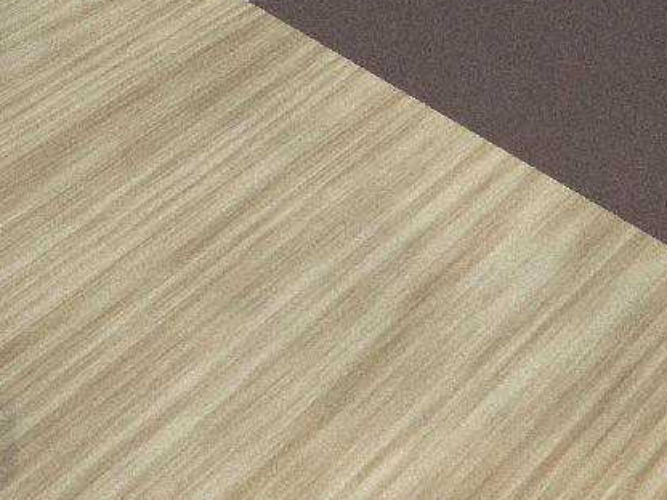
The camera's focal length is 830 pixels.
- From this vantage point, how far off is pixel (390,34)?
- 1444 millimeters
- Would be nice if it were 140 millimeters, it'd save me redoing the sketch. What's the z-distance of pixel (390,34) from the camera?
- 1444 millimeters
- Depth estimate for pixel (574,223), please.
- 228 millimeters
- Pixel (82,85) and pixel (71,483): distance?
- 145 millimeters
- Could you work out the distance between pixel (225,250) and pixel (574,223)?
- 98 millimeters
